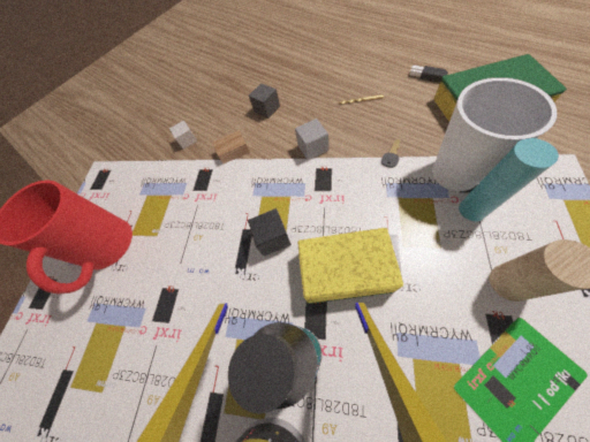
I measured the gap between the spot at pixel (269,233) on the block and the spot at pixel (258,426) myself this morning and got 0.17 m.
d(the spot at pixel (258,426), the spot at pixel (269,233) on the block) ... 0.17 m
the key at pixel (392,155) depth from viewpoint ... 0.325 m
